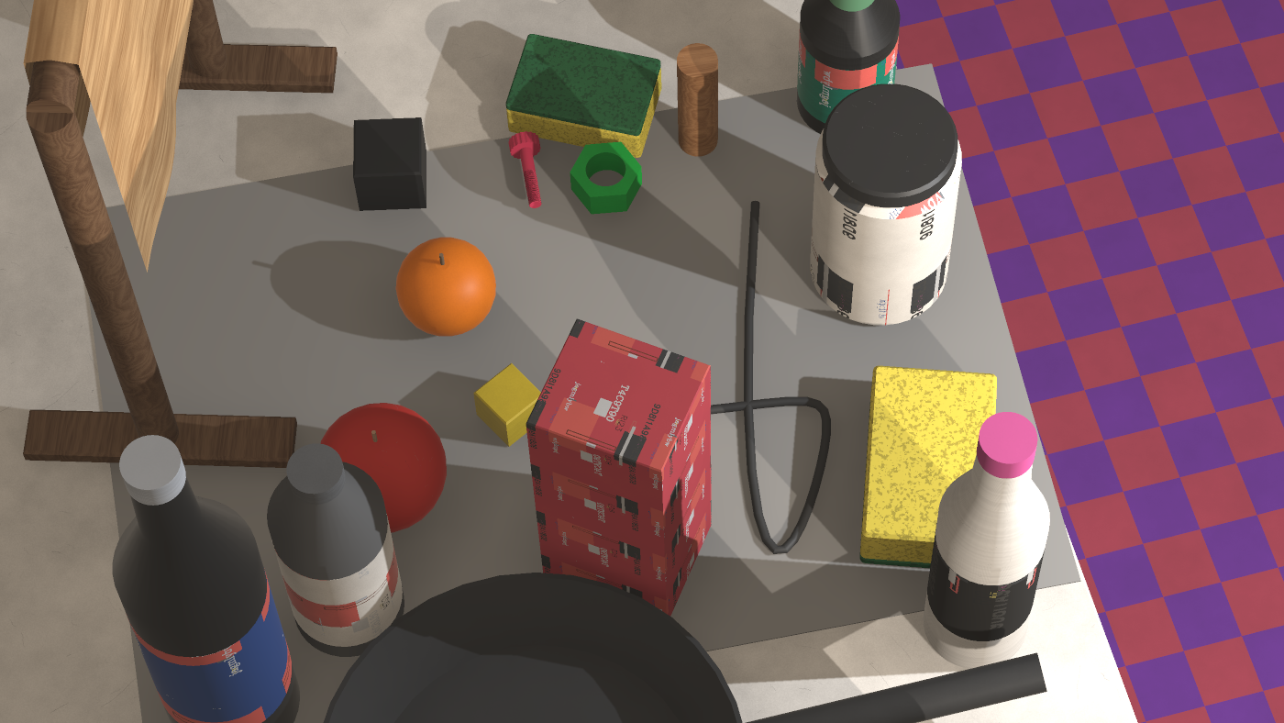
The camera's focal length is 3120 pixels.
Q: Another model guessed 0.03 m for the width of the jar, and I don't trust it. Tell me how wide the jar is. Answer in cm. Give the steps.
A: Distance ≈ 180.5 cm
Edges: (814, 200), (956, 208)
Apparent span = sqrt((956 - 814)^2 + (208 - 200)^2) = 142 px
Real span = distance * apparent span / focal length = 180.5 * 142 / 3120 = 8.2 cm
